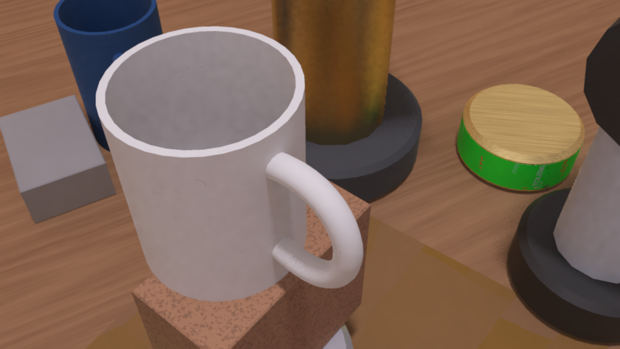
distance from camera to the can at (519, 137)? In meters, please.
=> 0.434 meters.
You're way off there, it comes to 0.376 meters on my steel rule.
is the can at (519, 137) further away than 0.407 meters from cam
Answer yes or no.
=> No.
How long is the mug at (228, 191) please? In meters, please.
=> 0.09 meters.
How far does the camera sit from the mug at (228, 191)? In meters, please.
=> 0.175 meters.
